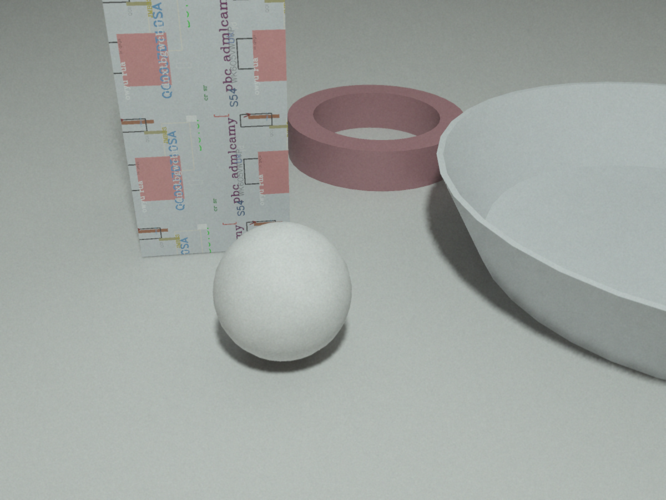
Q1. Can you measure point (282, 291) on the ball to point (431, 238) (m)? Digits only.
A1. 0.13

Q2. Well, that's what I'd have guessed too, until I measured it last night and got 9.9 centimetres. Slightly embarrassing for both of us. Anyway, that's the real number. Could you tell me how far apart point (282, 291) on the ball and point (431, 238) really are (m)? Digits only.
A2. 0.099

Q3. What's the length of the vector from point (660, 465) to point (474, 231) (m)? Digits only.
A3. 0.085

